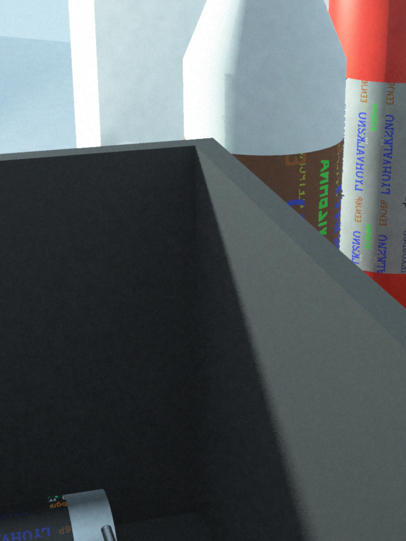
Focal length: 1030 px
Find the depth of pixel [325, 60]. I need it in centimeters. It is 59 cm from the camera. 59 cm
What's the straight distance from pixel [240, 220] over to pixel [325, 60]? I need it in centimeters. Approximately 17.9 cm
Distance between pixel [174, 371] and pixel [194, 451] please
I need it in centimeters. Approximately 5.3 cm
